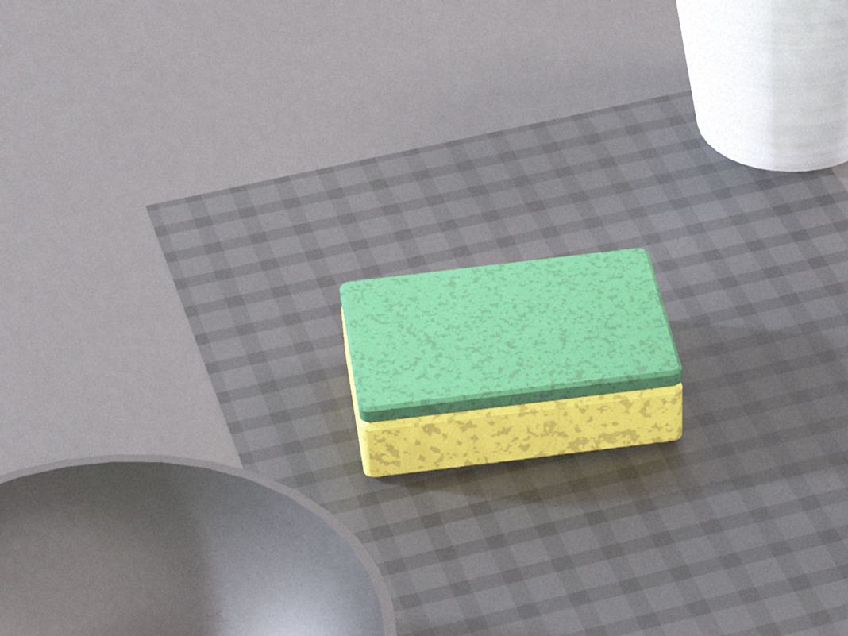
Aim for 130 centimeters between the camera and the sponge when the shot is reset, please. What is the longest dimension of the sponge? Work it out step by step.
Depth ≈ 84.3 cm
Edge pixels: (350, 381), (673, 341)
Size in the image = sqrt((673 - 350)^2 + (381 - 341)^2) = 325 px
Focal length ≈ 2960 px
Actual size = depth * size in the image / focal length = 84.3 * 325 / 2960 = 9.3 cm
